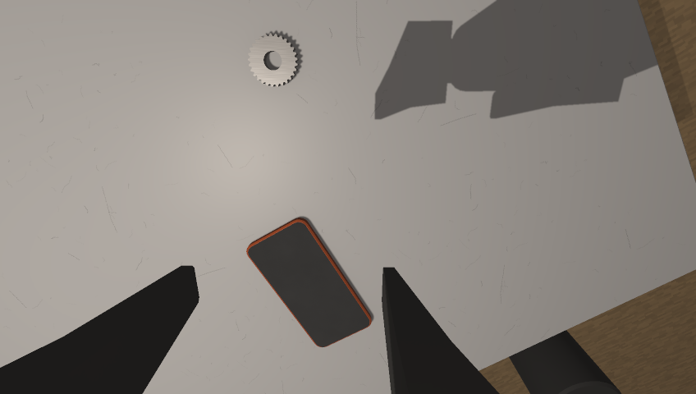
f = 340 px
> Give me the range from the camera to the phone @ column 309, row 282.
Approx. 35 centimeters.
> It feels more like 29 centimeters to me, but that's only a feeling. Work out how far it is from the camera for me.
Approx. 35 centimeters.
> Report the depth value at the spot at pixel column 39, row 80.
Approx. 29.2 centimeters.
